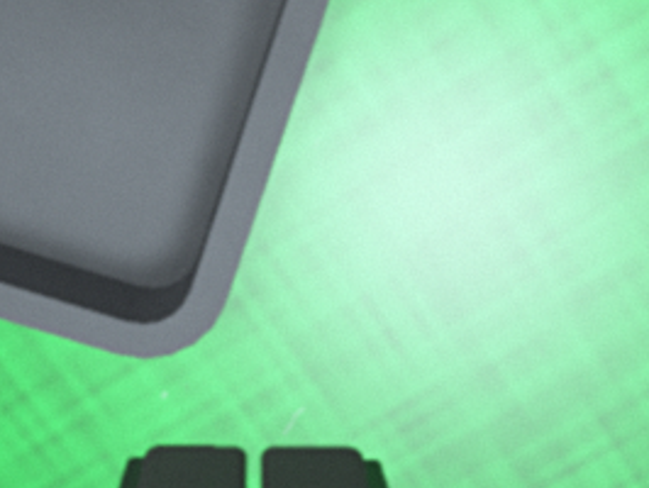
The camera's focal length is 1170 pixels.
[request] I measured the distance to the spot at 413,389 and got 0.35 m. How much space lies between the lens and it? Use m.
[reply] 0.35 m.
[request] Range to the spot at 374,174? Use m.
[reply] 0.329 m.
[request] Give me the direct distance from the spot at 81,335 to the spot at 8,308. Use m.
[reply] 0.02 m.
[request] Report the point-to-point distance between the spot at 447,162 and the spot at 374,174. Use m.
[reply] 0.021 m.
